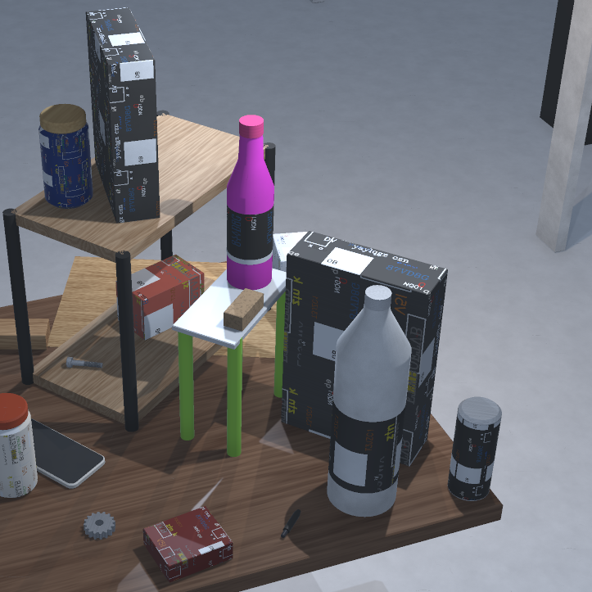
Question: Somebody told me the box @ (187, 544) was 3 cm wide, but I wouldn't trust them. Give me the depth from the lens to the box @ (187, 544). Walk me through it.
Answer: Physical size ≈ 9.3 cm
Edges: (152, 557), (223, 529)
Apparent size = √((223 - 152)² + (557 - 529)²) = 76 px
Focal length ≈ 1300 px
Distance from the camera = focal length × physical size / apparent size = 1300 × 9.3 / 76 = 159.1 cm
